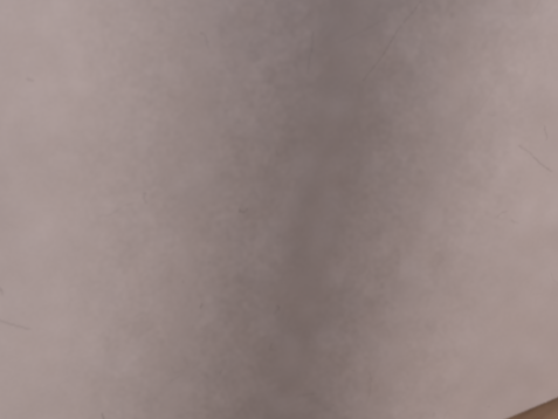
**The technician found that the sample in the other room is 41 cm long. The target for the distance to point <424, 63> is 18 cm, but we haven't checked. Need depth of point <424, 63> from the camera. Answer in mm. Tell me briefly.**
About 269 millimeters.

